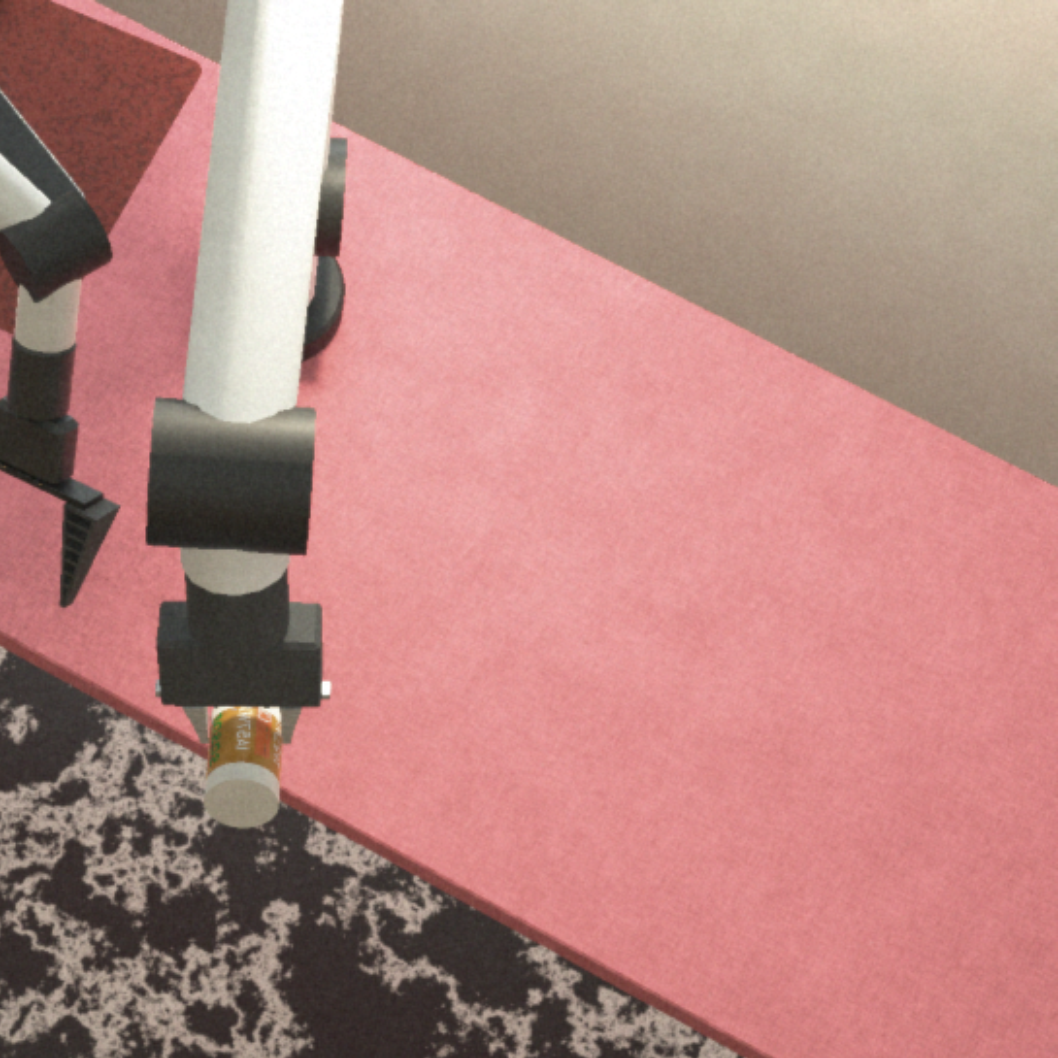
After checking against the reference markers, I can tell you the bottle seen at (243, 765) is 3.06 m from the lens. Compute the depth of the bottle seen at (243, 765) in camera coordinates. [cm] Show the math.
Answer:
Distance from the camera: about 306.0 cm (your figure)
So the depth is 306.0 cm.
